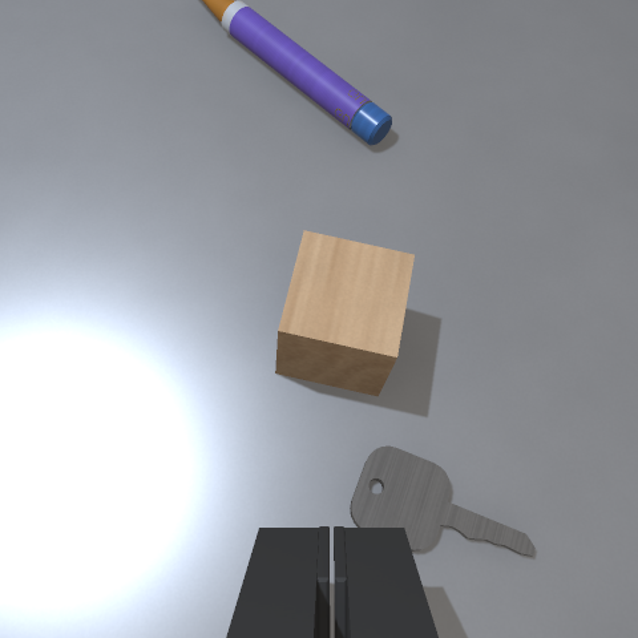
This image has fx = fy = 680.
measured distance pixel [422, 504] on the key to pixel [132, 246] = 4.4 inches
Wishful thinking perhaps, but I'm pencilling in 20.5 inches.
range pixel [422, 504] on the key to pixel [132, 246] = 4.4 inches
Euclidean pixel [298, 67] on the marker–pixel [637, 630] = 7.5 inches
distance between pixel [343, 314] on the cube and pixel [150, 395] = 2.3 inches
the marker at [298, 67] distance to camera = 8.9 inches
